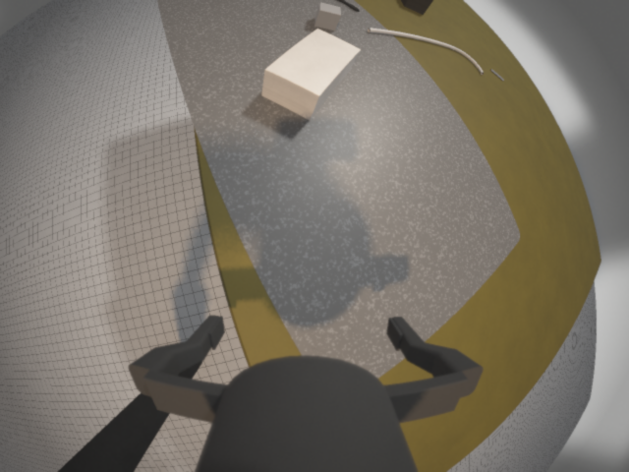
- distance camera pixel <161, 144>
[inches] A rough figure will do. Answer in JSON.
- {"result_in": 41}
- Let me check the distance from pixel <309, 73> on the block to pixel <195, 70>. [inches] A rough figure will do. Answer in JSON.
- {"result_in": 4}
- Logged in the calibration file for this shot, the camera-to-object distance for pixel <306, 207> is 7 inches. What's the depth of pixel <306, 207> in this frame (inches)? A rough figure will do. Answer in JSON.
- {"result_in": 7}
